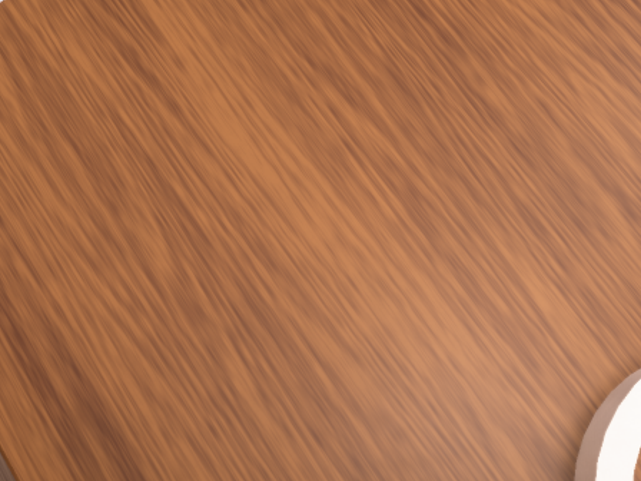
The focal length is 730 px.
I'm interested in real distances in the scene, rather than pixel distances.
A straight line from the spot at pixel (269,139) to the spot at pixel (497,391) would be 0.118 m long.
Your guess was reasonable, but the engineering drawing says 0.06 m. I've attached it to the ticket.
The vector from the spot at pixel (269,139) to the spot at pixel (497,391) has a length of 0.06 m.
